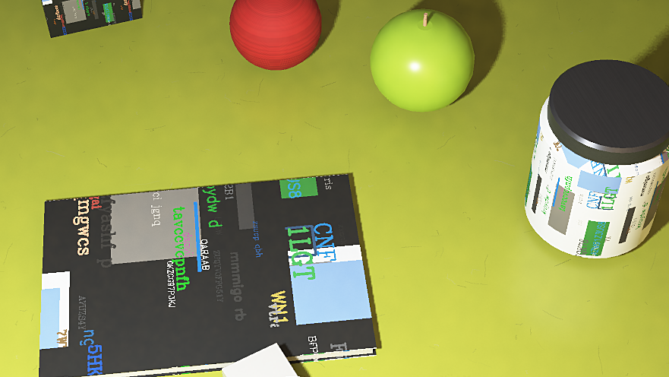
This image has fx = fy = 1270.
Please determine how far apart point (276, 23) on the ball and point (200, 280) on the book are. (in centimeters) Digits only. 19.6
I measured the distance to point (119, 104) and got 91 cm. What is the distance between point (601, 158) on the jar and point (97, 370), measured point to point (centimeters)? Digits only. 32.4
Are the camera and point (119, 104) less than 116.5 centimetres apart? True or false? True
